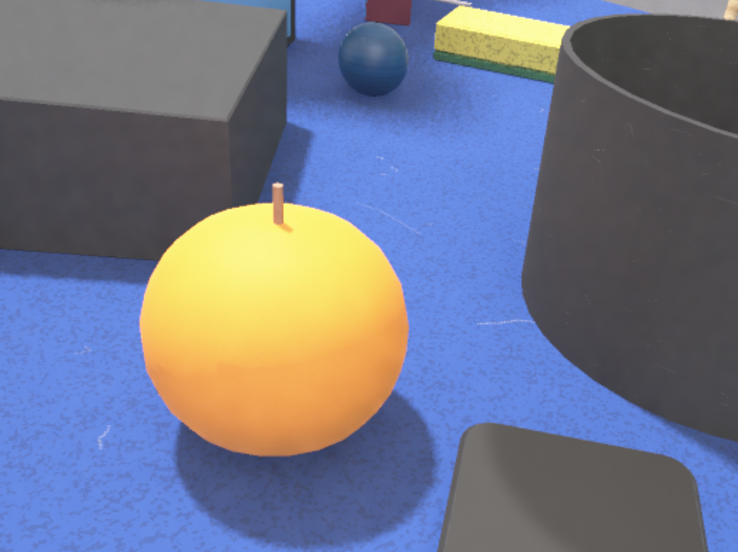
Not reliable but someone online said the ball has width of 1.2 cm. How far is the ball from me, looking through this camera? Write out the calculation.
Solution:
True size ≈ 4.2 cm
Endpoints: (338, 59), (408, 59)
Apparent size = 408 − 338 = 70 px
Focal length ≈ 760 px
Distance = focal length × true size ÷ apparent size = 760 × 4.2 ÷ 70 = 45.6 cm
